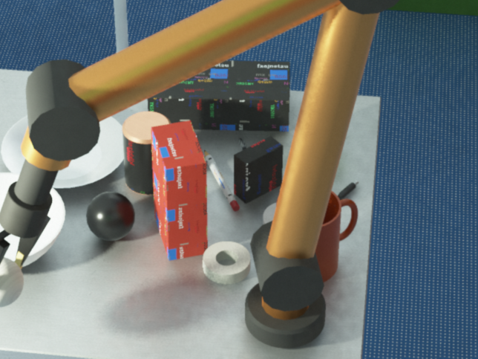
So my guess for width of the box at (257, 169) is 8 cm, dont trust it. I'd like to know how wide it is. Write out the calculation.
Depth ≈ 237.2 cm
Opposite edges: (234, 182), (282, 157)
Span in the image = √((282 − 234)² + (182 − 157)²) = 54 px
Focal length ≈ 1590 px
Real span = depth × span in the image ÷ focal length = 237.2 × 54 ÷ 1590 = 8.1 cm
